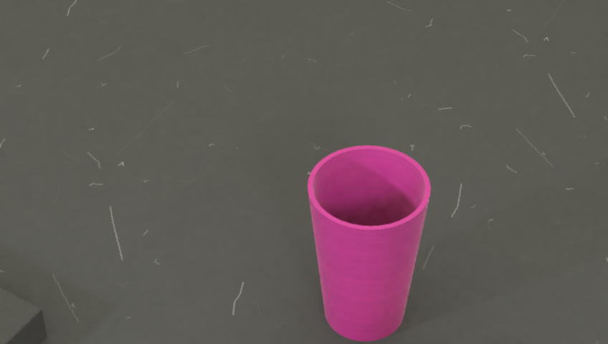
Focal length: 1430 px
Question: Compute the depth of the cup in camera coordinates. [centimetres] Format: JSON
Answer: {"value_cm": 82.6}

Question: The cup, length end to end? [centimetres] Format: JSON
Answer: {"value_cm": 12.2}

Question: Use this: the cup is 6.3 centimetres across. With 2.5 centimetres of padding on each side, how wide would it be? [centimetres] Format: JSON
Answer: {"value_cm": 11.3}

